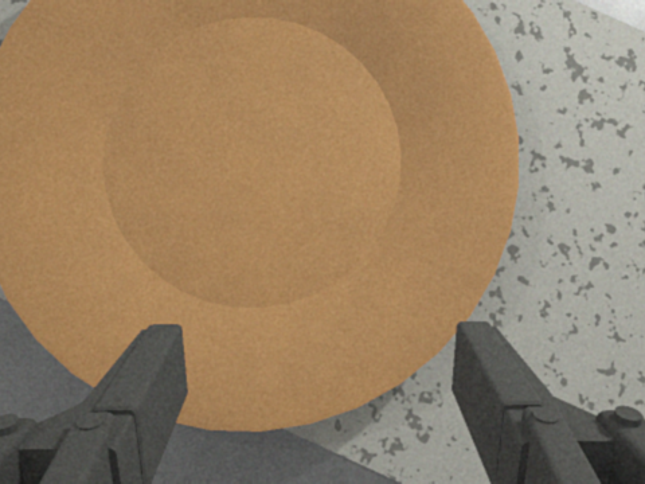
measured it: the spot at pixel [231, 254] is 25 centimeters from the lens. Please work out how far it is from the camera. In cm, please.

25

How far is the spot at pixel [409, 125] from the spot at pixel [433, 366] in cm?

11.3

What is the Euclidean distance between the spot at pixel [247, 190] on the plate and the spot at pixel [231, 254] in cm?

3.1

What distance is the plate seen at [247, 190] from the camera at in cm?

25.3

